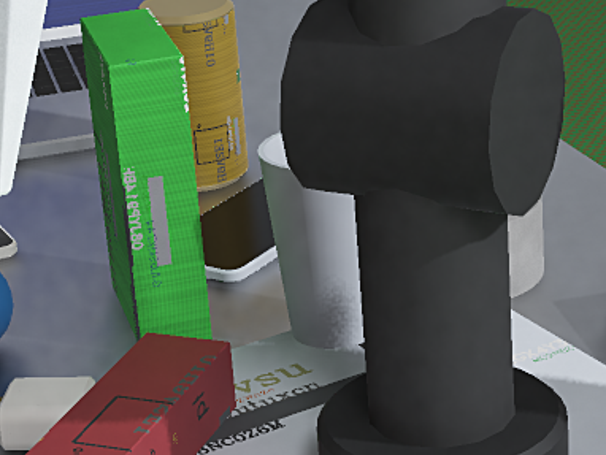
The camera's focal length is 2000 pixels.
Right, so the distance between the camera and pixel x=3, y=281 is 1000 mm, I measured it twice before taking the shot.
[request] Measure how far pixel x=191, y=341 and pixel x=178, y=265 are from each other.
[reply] around 68 mm
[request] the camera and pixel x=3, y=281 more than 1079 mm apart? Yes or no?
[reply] no
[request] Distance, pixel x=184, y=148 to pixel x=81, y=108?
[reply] around 356 mm
